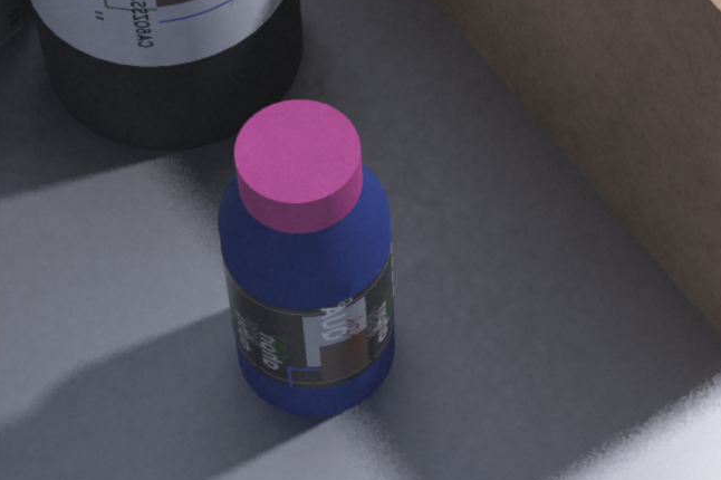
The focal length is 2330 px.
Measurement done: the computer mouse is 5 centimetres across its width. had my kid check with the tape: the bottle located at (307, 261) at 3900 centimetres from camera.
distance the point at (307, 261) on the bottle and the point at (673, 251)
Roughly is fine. 12 centimetres.
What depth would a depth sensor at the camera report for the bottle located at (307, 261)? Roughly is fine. Roughly 56 centimetres. The 3900 centimetres figure must have the wrong number or unit.
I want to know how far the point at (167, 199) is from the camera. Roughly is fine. 66 centimetres.
